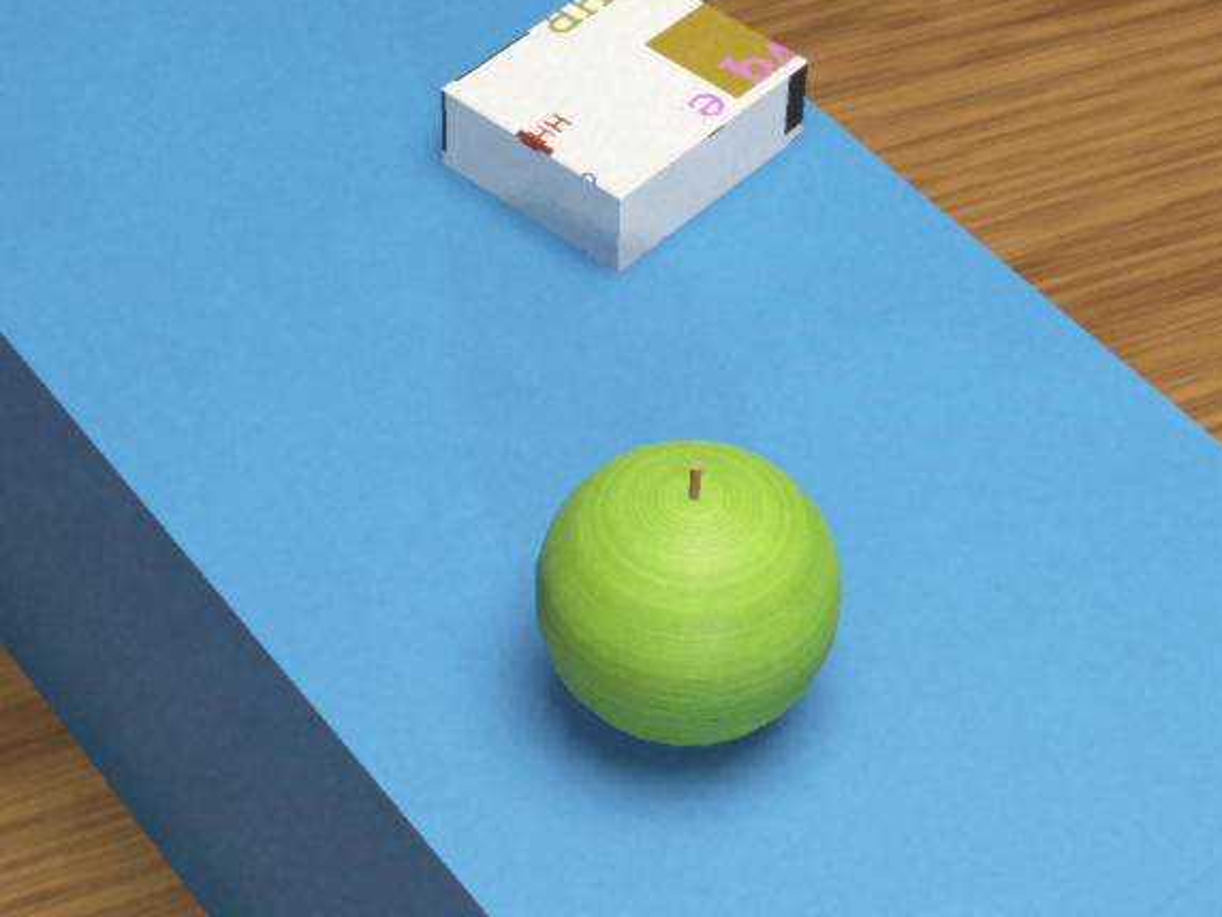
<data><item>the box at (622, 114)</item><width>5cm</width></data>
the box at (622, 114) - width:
5cm
